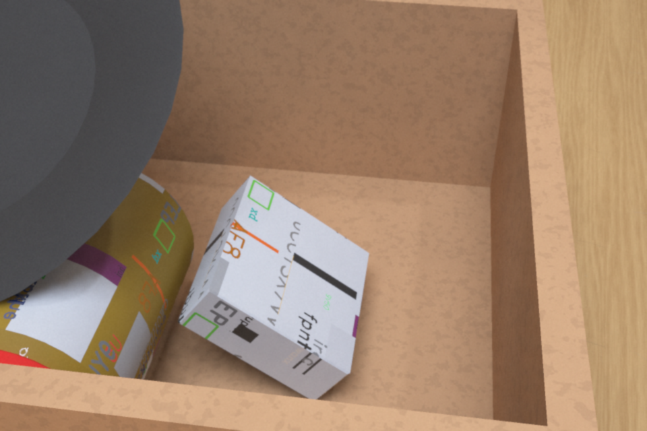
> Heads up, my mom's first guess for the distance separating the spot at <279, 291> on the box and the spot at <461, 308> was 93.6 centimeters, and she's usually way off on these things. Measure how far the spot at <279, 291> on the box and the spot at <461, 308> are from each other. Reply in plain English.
Looks like 10.9 centimeters.
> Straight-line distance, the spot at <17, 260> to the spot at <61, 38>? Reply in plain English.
~10.5 centimeters
